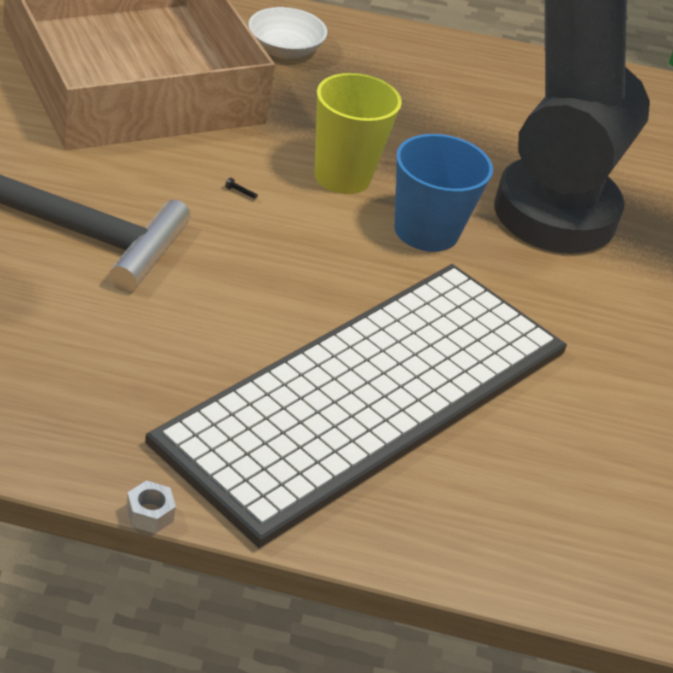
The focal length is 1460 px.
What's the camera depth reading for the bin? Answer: 154.5 centimeters
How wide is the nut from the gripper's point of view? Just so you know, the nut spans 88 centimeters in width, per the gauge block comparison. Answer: I think there's been a mix-up: it looks like 3.6 centimeters, not 88 centimeters.
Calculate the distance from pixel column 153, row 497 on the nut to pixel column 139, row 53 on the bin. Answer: 62.3 centimeters
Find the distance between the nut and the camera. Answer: 108.4 centimeters
